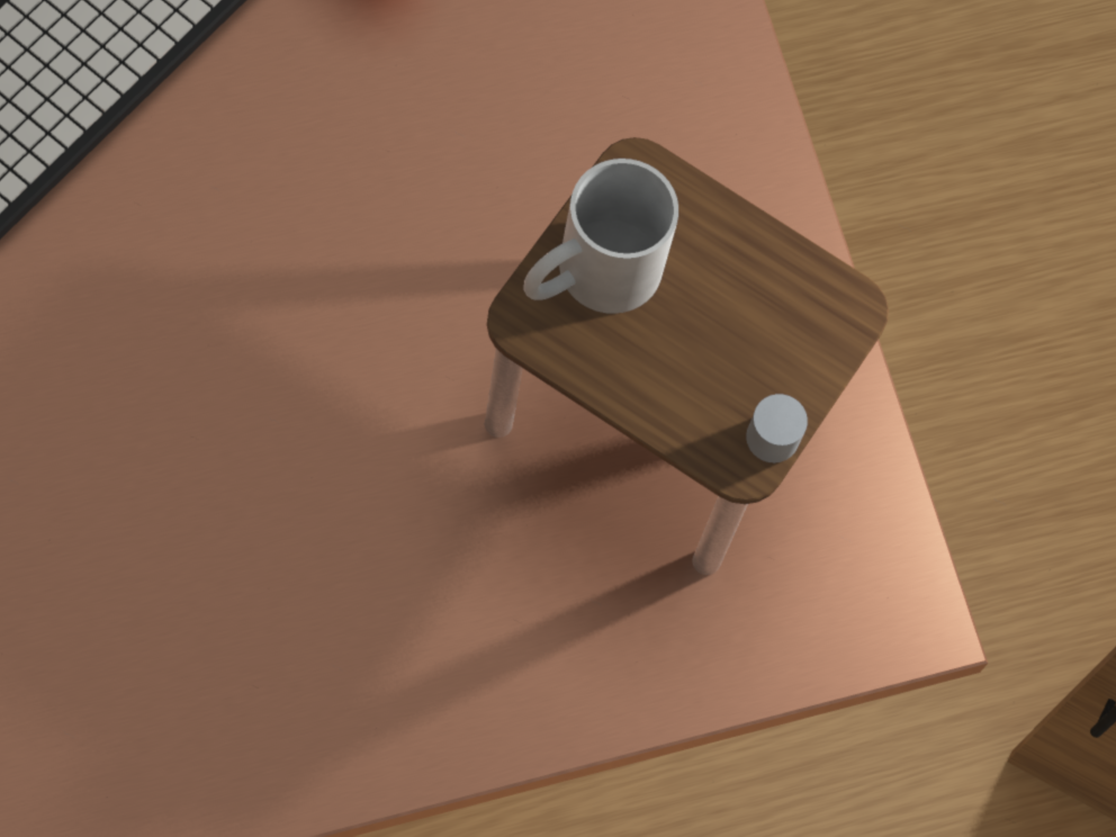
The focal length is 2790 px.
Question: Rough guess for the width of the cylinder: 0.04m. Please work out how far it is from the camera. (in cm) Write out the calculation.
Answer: Physical span ≈ 3.2 cm
Edge pixels: (753, 418), (800, 438)
Apparent span = √((800 - 753)² + (438 - 418)²) = 51 px
Distance = focal length · physical span / apparent span = 2790 · 3.2 / 51 = 175.1 cm
